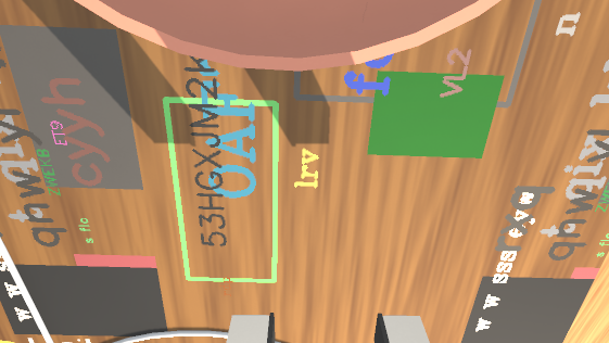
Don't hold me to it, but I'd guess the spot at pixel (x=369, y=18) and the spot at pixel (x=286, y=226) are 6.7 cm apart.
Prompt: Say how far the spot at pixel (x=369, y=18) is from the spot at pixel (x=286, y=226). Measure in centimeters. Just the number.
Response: 11.1

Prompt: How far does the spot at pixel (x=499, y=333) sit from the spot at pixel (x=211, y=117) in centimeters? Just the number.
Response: 20.7

